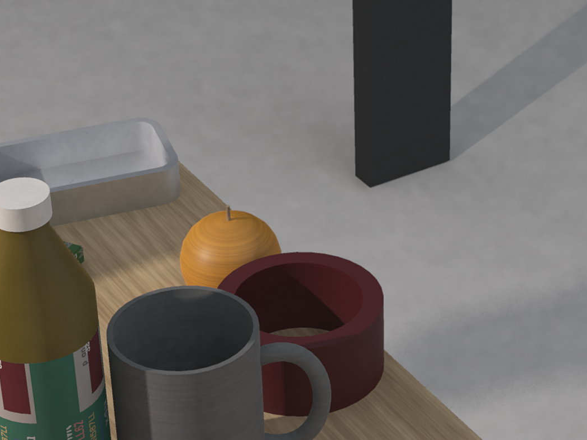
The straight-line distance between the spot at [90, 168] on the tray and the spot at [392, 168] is 153.5 cm.
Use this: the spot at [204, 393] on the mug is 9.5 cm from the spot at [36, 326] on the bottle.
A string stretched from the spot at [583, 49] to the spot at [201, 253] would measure 213.4 cm.
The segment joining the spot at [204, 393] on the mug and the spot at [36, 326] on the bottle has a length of 9.5 cm.
